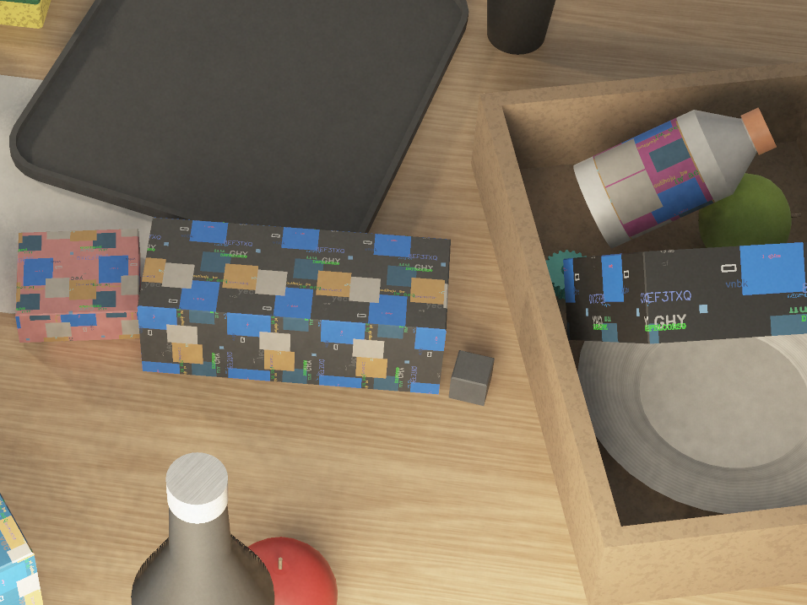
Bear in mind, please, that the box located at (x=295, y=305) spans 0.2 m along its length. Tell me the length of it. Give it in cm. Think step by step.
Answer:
Physical size = 20.0 cm, as given
Answer: 20.0 cm
